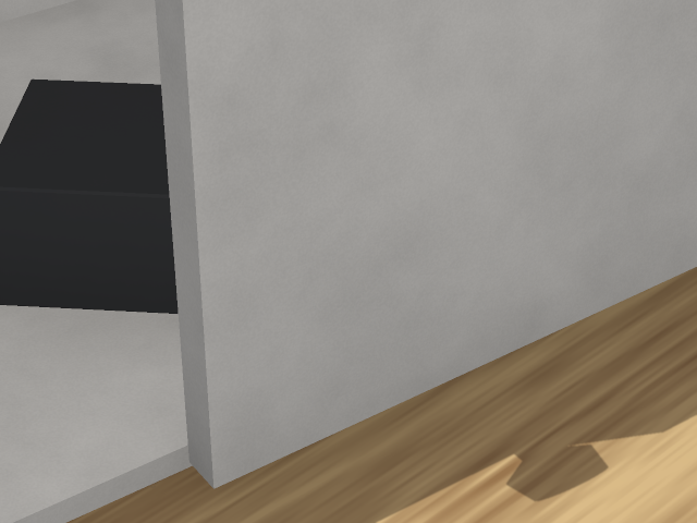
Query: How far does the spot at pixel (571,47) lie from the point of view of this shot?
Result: 48 centimetres
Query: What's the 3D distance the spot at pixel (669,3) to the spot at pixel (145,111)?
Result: 18 centimetres
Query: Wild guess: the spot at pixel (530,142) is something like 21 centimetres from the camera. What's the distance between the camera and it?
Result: 49 centimetres
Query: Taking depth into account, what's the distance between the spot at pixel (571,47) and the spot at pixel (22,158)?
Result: 18 centimetres
